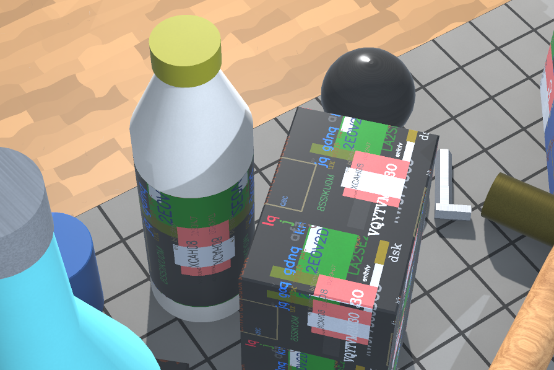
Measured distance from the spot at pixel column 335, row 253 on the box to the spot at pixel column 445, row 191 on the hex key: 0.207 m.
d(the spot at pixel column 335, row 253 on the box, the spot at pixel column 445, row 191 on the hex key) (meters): 0.207
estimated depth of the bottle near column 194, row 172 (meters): 0.502
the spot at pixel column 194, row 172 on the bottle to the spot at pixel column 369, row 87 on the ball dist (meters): 0.157
